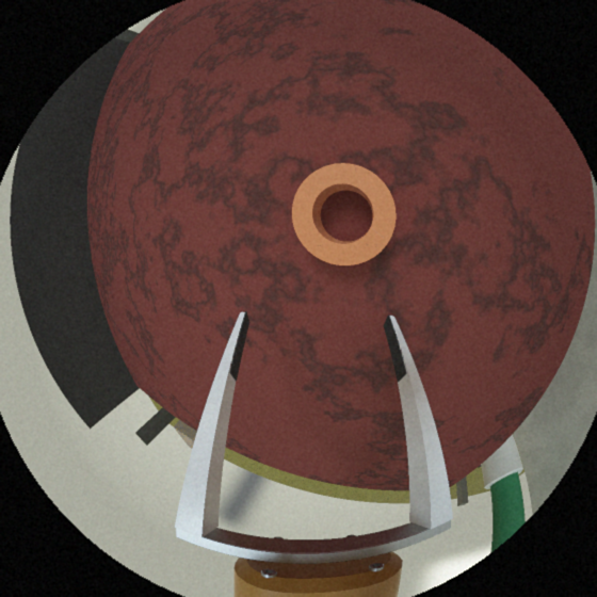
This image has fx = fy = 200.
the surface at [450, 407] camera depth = 12.5 centimetres
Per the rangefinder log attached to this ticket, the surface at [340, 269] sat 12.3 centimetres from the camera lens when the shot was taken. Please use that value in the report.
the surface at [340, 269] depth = 12.3 centimetres
